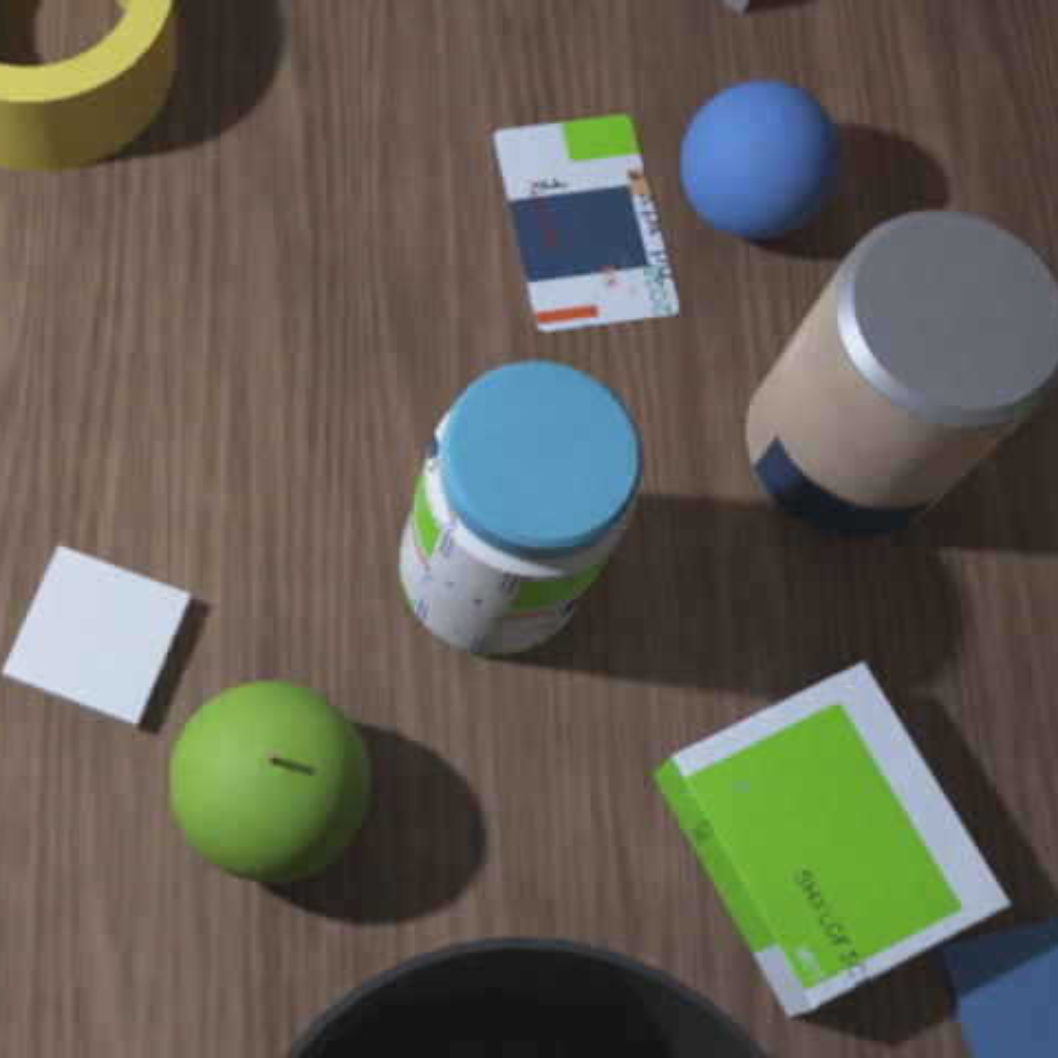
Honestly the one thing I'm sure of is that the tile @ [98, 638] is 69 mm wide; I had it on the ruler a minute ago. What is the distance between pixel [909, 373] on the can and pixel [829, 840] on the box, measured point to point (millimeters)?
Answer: 209 mm
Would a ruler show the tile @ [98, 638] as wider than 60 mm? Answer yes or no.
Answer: yes
